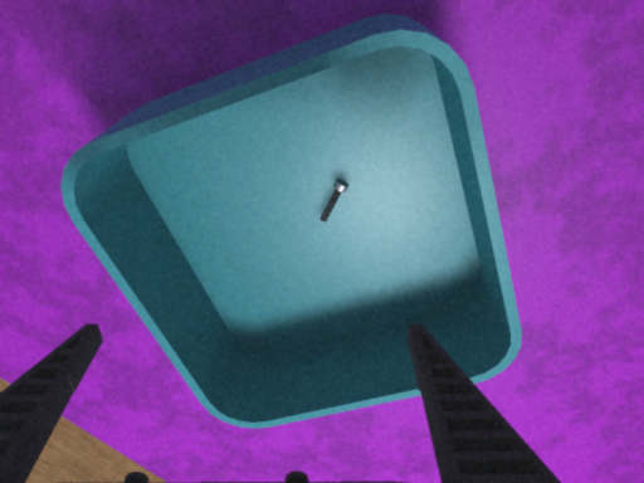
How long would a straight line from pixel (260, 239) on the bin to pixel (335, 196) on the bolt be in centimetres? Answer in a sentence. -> As the crow flies, pixel (260, 239) on the bin to pixel (335, 196) on the bolt is 5.3 centimetres.
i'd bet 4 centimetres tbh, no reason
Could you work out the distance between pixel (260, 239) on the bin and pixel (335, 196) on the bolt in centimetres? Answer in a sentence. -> The distance from pixel (260, 239) on the bin to pixel (335, 196) on the bolt is 5.3 centimetres.
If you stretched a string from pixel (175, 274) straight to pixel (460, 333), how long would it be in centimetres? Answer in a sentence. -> Measured in 3D, the distance from pixel (175, 274) to pixel (460, 333) is 16.6 centimetres.
